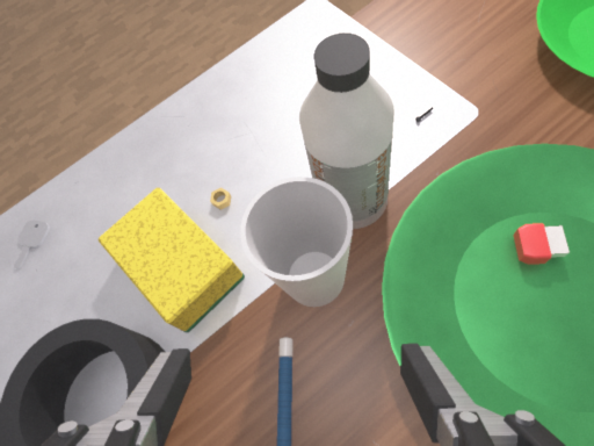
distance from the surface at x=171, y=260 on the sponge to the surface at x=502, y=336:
24.7 cm
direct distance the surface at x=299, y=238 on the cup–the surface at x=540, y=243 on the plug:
17.4 cm
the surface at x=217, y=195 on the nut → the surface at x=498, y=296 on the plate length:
24.3 cm
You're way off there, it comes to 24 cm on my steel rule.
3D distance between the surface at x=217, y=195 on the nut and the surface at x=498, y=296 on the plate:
24 cm
